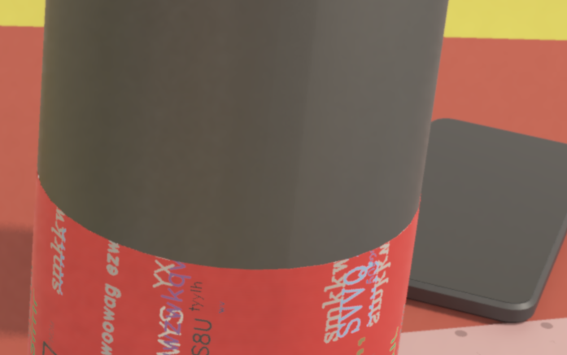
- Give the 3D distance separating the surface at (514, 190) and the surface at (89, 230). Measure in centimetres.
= 39.6
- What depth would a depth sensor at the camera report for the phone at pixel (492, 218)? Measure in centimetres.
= 76.3
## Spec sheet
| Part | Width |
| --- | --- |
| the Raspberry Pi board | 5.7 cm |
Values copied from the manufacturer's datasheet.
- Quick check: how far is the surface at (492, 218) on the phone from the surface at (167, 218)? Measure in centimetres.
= 37.4
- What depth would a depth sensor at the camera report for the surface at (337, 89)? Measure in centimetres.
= 39.4
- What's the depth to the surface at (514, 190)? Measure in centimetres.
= 78.8
